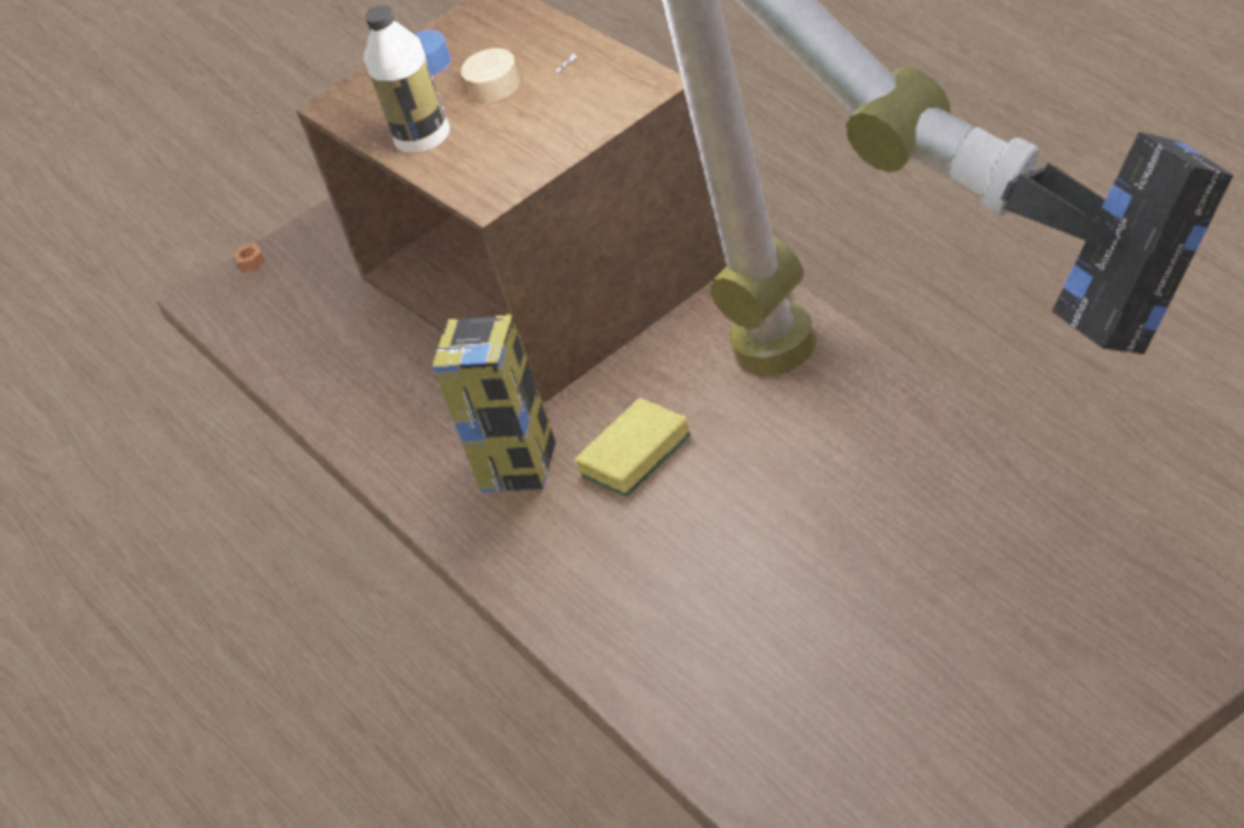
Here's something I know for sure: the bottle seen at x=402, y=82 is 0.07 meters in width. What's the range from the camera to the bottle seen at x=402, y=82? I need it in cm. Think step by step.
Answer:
Physical span = 7.0 cm (from the question)
Endpoints: (374, 87), (426, 69)
Span in the image = √((426 - 374)² + (87 - 69)²) = 55 px
Focal length ≈ 3000 px
Depth = focal length · physical span / span in the image = 3000 · 7.0 / 55 = 381.8 cm
